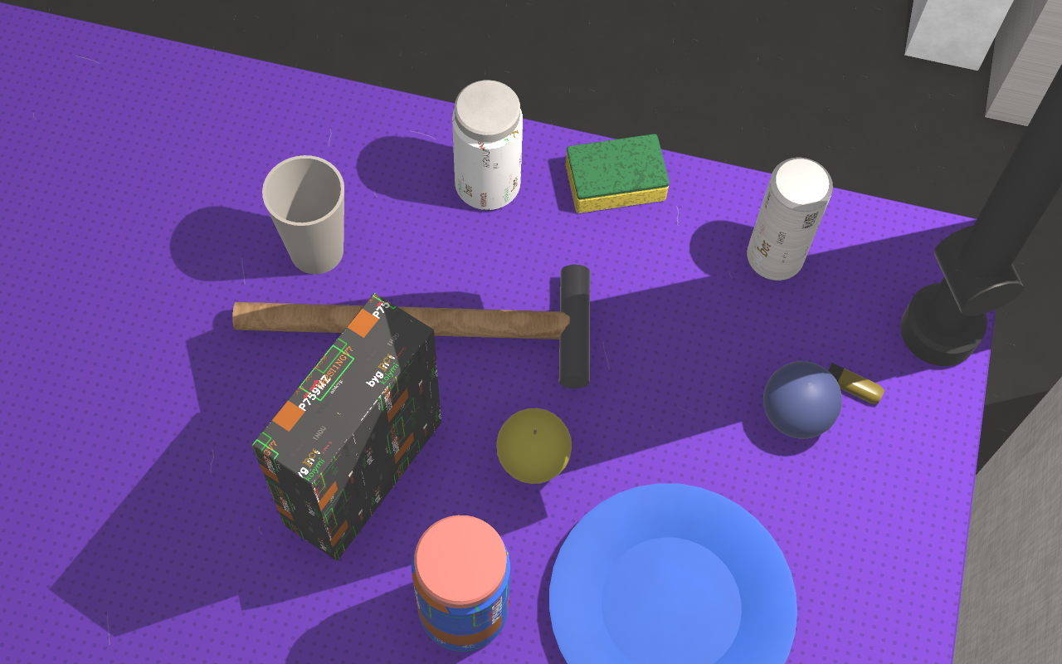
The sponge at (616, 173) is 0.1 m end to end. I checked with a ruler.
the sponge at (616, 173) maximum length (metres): 0.1
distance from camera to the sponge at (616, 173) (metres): 1.51
